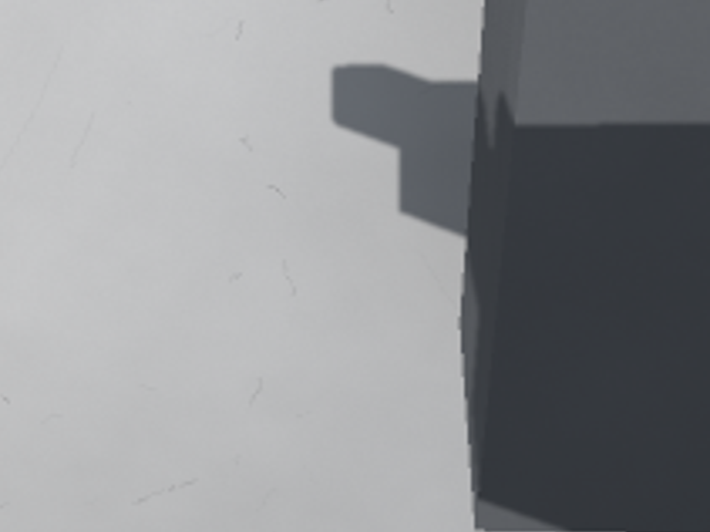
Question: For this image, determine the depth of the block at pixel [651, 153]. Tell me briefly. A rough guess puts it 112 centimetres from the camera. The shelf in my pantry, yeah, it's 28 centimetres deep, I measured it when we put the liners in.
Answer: Estimated at 15 centimetres.

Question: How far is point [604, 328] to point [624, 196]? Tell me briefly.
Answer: Estimated: 2 centimetres.

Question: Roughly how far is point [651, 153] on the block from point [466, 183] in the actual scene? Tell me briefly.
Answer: That's roughly 7 centimetres.

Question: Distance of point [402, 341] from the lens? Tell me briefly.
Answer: It's roughly 24 centimetres from the lens.

